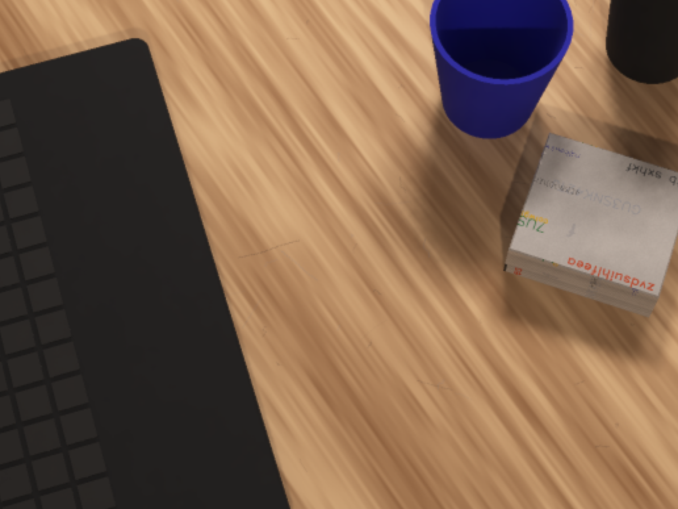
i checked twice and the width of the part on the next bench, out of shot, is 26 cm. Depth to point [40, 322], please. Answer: 79 cm
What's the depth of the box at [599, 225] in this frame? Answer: 80 cm
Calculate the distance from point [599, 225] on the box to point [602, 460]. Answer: 12 cm
